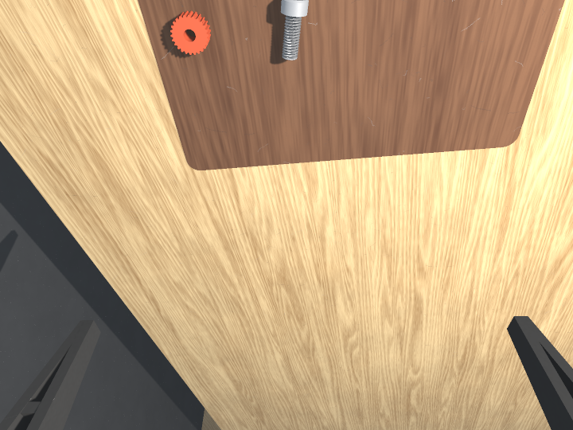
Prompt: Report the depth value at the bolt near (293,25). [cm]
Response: 27.4 centimeters

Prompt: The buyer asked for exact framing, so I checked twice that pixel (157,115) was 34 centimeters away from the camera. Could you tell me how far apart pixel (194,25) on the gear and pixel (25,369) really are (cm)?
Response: 63.4 centimeters

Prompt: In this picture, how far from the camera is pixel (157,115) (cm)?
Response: 34 centimeters

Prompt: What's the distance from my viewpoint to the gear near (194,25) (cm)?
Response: 28.1 centimeters

